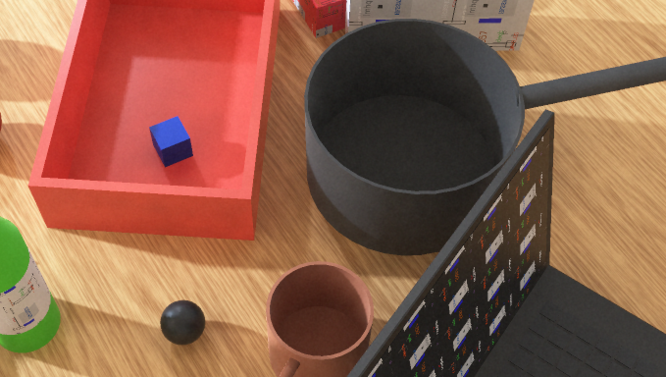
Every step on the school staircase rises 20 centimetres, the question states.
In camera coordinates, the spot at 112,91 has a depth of 98.3 centimetres.
